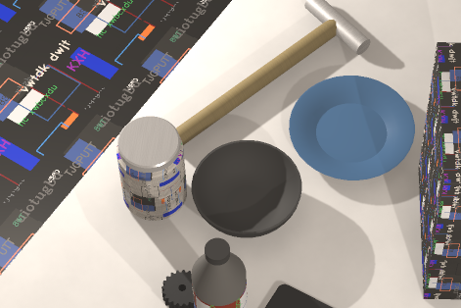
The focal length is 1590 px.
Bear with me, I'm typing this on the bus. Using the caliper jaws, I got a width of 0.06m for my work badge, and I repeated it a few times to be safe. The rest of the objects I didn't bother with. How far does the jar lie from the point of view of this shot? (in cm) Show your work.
Real span ≈ 8.3 cm
Edges: (120, 172), (184, 163)
Span in pixels = √((184 - 120)² + (172 - 163)²) = 65 px
Depth = focal length · real span / span in pixels = 1590 · 8.3 / 65 = 203.0 cm
